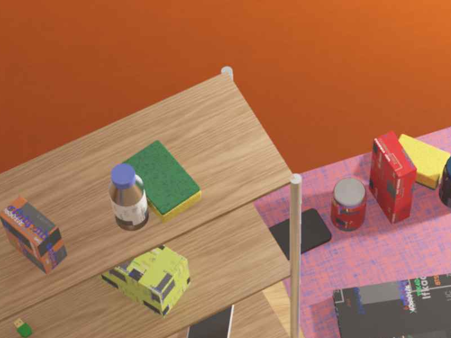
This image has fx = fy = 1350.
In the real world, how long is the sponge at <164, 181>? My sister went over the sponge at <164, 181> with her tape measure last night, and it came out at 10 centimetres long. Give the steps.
Actual span = 10.0 cm (from the question)
Answer: 10.0 cm
